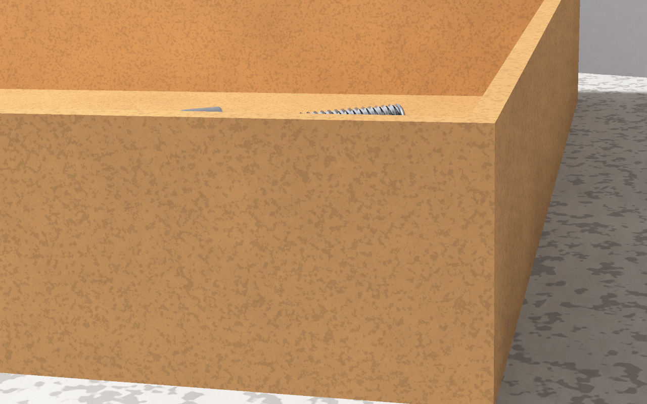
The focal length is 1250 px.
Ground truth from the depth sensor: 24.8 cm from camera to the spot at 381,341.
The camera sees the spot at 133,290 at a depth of 25.9 cm.
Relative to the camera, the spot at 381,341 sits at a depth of 24.8 cm.
